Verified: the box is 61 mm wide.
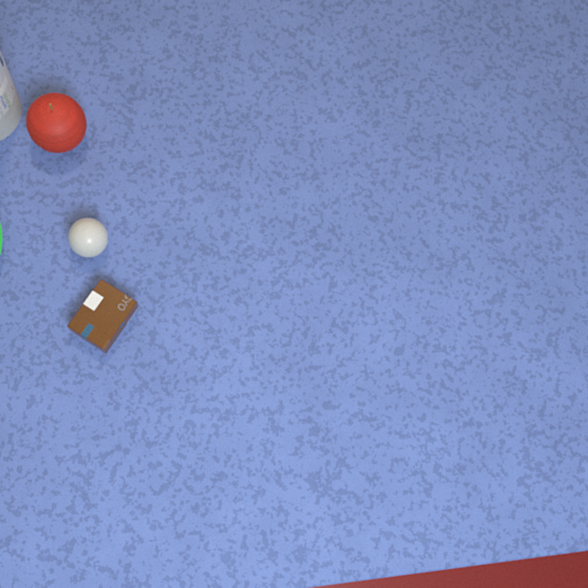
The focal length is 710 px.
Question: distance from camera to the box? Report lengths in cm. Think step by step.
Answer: True size = 6.1 cm (as stated)
Opposite edges: (84, 302), (123, 329)
Apparent size = √((123 − 84)² + (329 − 302)²) = 47 px
Depth = focal length × true size ÷ apparent size = 710 × 6.1 ÷ 47 = 92.1 cm
